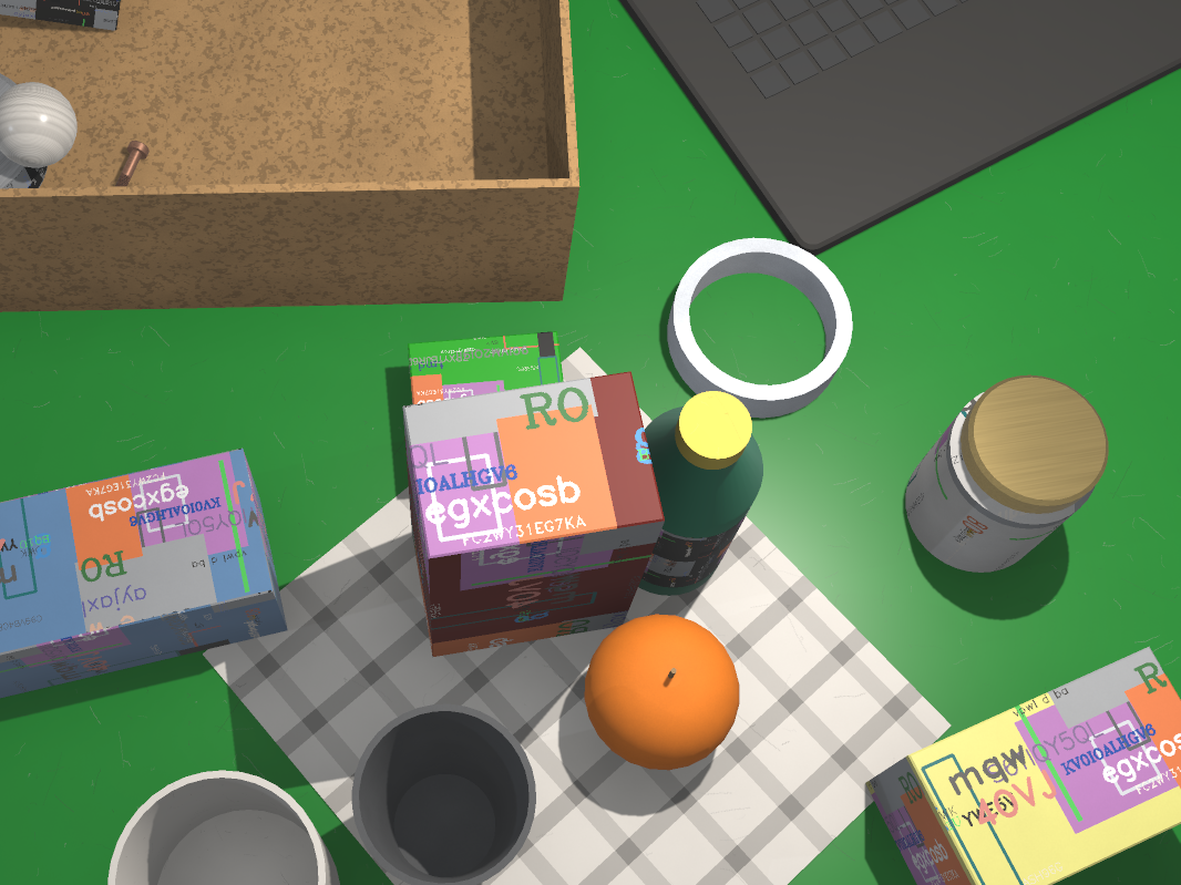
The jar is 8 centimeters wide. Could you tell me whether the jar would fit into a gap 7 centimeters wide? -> No
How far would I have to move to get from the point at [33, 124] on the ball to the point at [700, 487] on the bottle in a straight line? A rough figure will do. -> Approximately 46 centimeters
